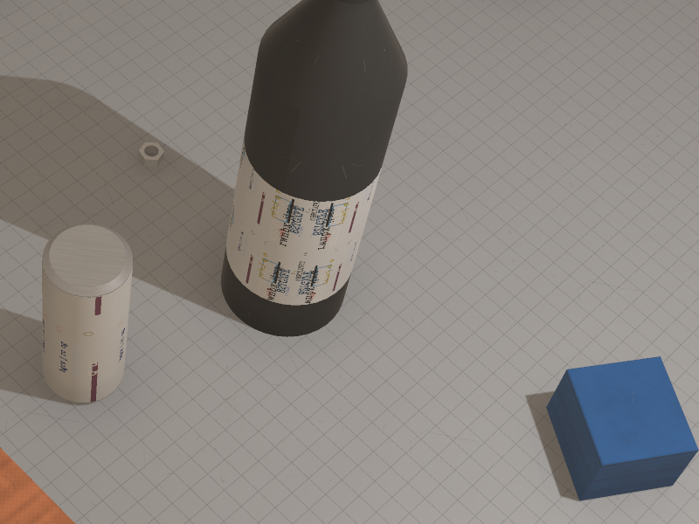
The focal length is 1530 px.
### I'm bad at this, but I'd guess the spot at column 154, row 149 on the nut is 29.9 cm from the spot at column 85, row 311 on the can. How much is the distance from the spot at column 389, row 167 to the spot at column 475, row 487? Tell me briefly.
The distance is about 26.9 cm.

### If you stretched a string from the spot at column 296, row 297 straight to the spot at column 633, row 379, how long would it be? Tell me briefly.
I'd say 23 cm.

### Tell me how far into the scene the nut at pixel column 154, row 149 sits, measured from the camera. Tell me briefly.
About 112 cm.

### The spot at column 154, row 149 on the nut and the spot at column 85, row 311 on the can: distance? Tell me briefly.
I'd say 24.5 cm.

